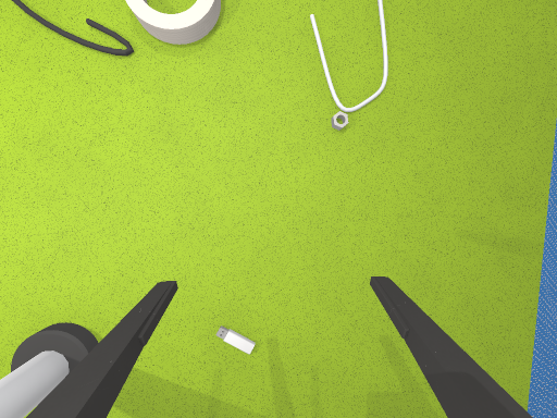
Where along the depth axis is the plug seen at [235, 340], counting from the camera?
28.2 centimetres
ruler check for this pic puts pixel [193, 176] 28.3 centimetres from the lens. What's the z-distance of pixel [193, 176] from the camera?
28.3 centimetres
